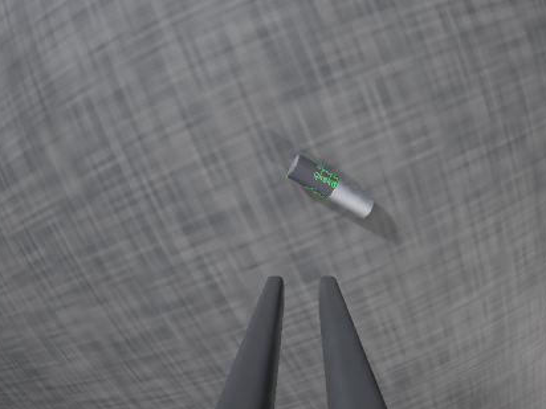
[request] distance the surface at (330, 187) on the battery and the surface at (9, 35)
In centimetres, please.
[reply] 22.8 centimetres
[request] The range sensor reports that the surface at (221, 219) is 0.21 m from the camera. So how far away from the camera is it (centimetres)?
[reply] 21 centimetres
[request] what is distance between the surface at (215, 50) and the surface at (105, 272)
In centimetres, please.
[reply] 15.5 centimetres
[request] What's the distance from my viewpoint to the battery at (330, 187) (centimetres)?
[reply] 19 centimetres
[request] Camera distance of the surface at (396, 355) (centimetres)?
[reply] 24.4 centimetres
